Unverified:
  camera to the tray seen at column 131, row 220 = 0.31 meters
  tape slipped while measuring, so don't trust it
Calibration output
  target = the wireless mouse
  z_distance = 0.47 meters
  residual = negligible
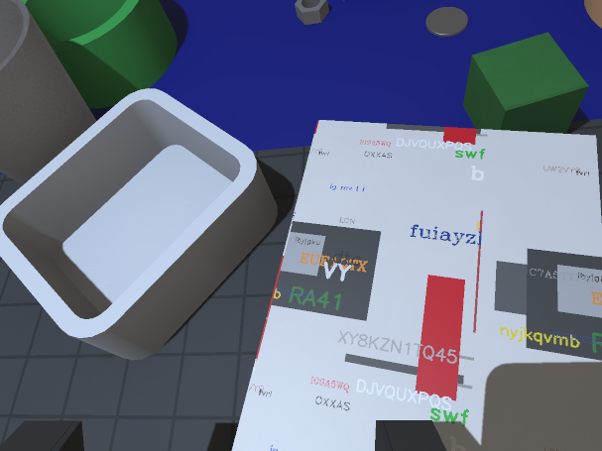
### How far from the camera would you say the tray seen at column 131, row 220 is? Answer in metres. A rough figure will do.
0.26

